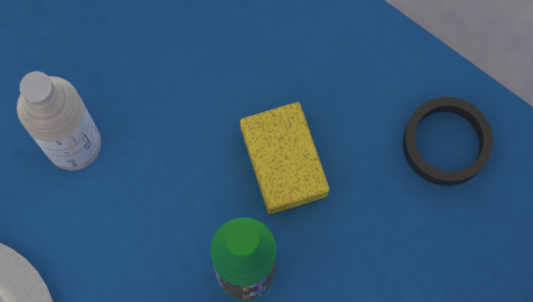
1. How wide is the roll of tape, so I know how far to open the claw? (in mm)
100
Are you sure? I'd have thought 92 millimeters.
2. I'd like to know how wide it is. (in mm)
100
